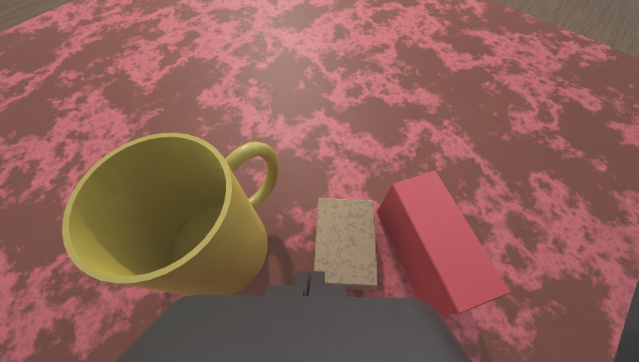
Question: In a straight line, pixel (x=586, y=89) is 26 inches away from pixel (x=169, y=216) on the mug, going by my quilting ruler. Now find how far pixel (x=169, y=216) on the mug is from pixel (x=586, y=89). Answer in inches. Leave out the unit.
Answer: 26

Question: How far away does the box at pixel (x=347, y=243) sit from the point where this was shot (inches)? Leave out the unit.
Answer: 11

